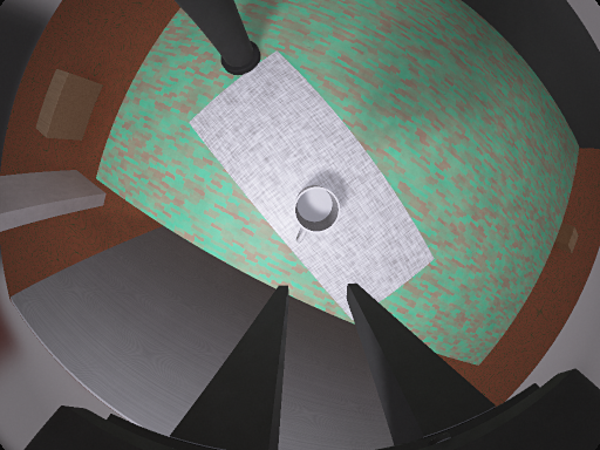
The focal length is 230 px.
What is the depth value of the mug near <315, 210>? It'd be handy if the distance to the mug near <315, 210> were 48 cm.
Close to 49 cm.
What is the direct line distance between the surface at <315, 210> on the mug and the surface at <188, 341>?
approx 54 cm
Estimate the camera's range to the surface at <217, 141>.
Approximately 46 cm.
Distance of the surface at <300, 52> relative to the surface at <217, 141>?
I'd say 28 cm.
